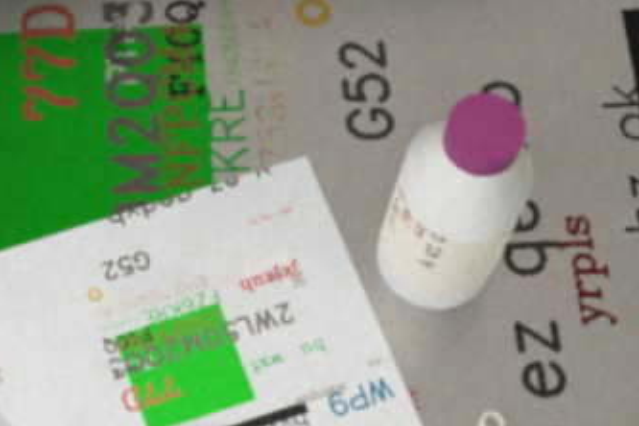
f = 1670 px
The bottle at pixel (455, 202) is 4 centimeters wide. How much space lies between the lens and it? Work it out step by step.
Real span = 4.0 cm, as given
Edges: (401, 171), (512, 227)
Apparent span = √((512 − 401)² + (227 − 171)²) = 124 px
Depth = focal length × real span ÷ apparent span = 1670 × 4.0 ÷ 124 = 53.9 cm
